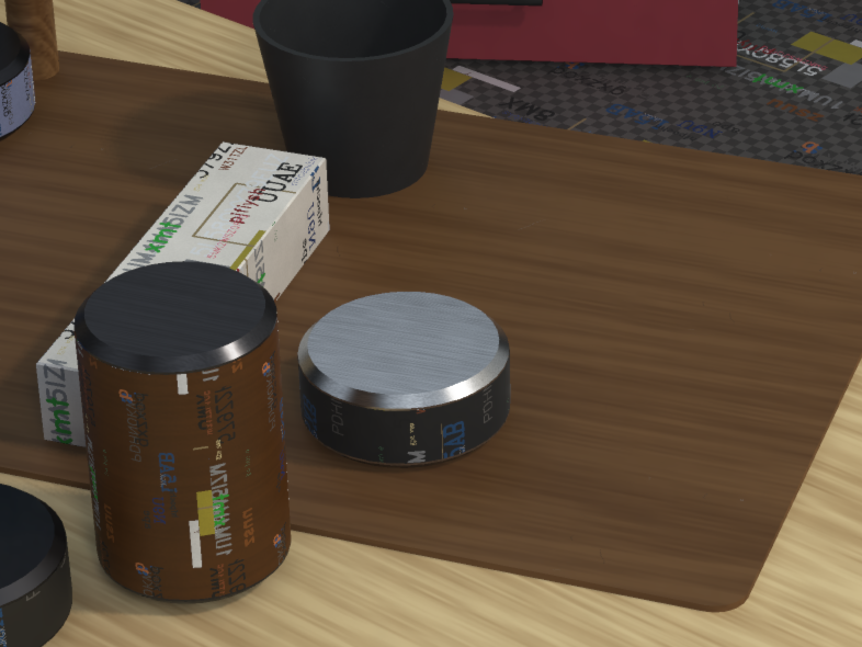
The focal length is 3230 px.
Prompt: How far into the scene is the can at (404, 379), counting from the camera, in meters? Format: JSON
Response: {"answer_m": 1.27}

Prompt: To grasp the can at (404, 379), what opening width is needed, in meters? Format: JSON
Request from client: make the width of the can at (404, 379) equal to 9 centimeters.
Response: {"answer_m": 0.08}

